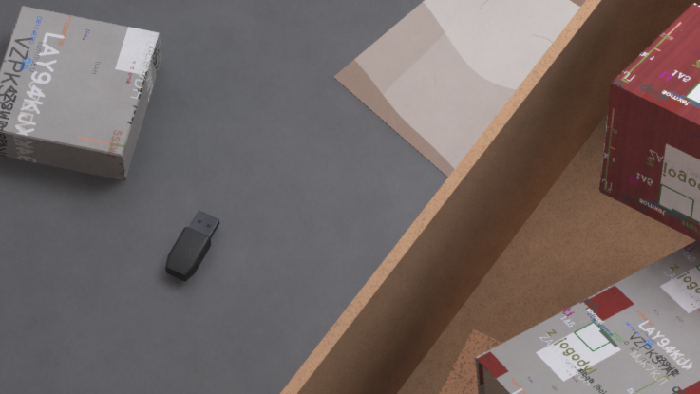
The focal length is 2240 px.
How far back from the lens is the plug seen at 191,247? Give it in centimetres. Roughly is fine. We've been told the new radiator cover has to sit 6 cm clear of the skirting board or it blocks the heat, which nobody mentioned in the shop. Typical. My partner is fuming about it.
113 cm
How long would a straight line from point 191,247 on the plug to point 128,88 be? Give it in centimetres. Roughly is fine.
9 cm
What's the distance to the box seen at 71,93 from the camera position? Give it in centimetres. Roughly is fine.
115 cm
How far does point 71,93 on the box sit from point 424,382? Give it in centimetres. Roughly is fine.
23 cm
